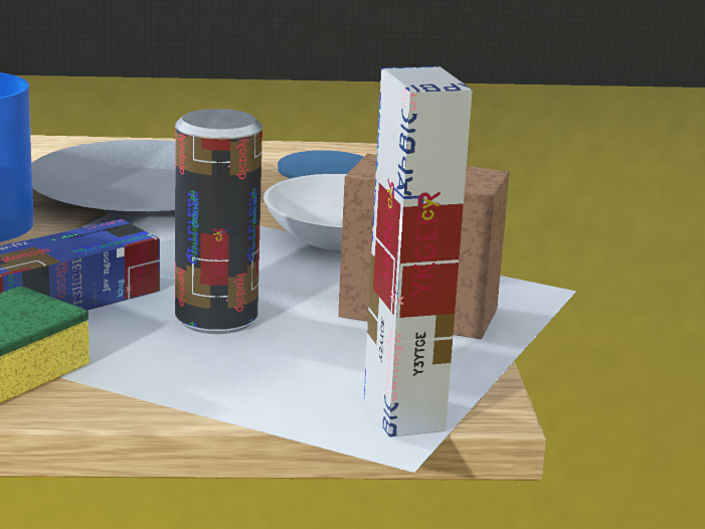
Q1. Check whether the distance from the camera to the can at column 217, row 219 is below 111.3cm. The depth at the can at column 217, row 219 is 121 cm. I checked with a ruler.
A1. No

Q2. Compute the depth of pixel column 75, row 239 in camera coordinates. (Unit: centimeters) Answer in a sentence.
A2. Measured from the camera, pixel column 75, row 239 is 130cm away.

